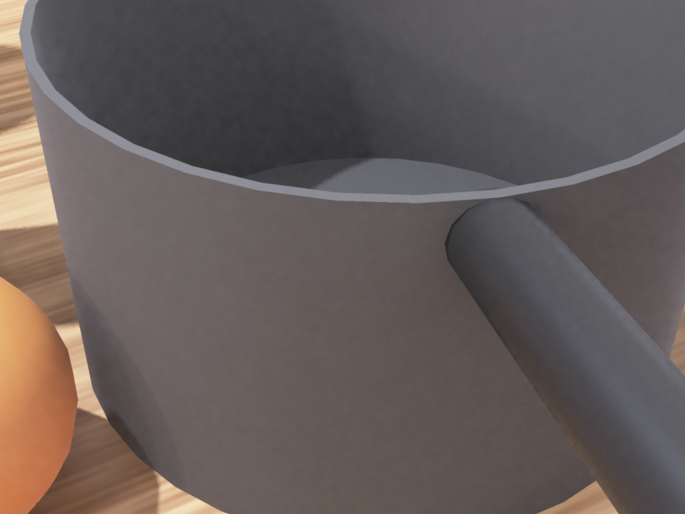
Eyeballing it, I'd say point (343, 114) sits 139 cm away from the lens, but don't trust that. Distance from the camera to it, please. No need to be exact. 45 cm
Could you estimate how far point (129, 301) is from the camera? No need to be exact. 29 cm
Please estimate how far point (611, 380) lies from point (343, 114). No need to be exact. 28 cm
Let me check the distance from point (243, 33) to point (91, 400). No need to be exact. 15 cm
